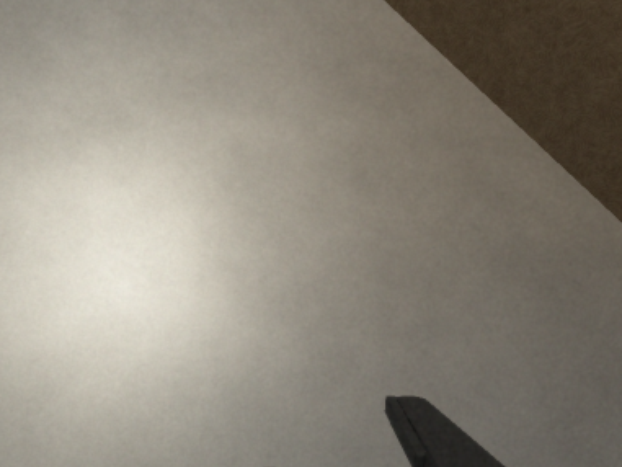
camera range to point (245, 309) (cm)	23.7
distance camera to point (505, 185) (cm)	31.7
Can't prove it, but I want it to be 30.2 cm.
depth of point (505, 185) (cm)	31.7
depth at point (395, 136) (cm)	31.1
